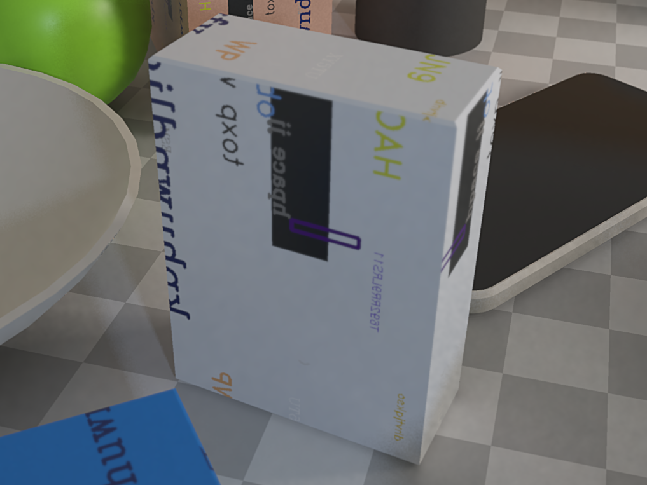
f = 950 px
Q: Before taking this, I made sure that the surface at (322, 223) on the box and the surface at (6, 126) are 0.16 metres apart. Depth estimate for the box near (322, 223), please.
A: 0.196 metres
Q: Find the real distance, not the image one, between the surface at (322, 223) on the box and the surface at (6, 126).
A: 0.16 metres
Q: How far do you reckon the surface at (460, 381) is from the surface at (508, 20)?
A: 0.26 metres
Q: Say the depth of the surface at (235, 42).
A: 0.2 metres
